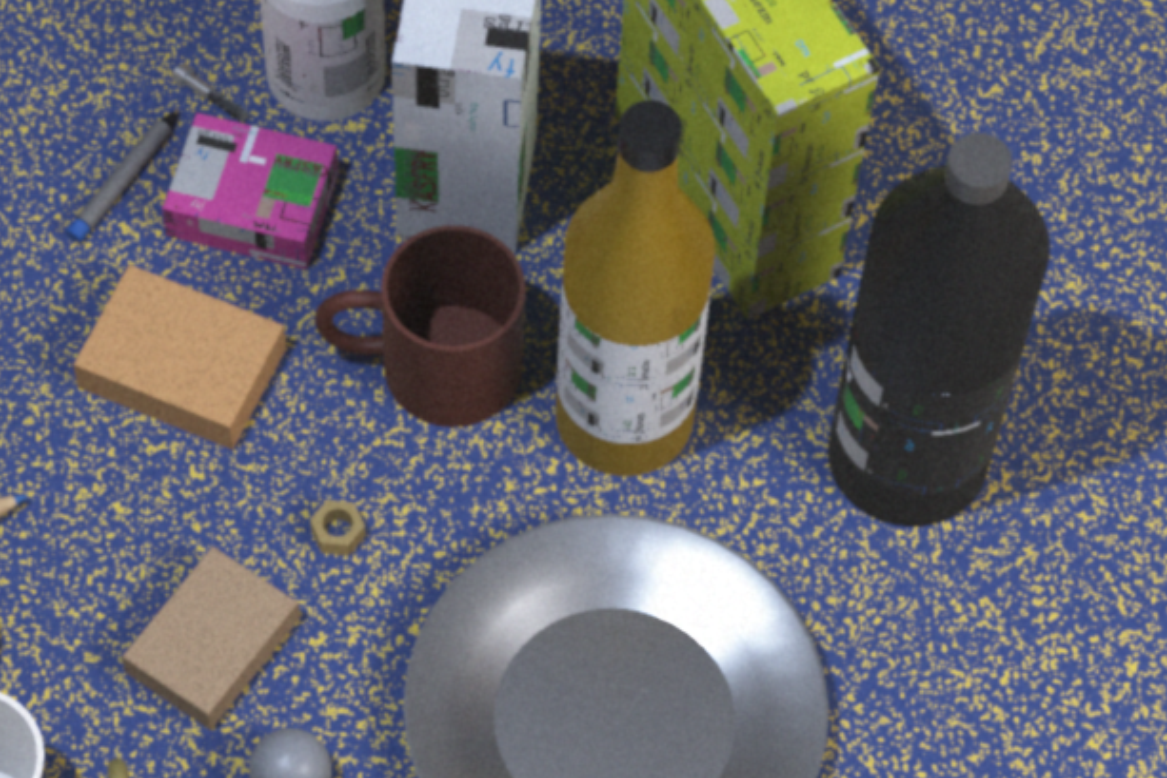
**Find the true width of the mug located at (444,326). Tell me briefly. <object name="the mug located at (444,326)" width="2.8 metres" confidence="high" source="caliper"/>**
Roughly 0.1 metres. The 2.8 metres figure must have the wrong number or unit.

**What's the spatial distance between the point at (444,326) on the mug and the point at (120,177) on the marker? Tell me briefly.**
About 0.2 metres, straight-line.

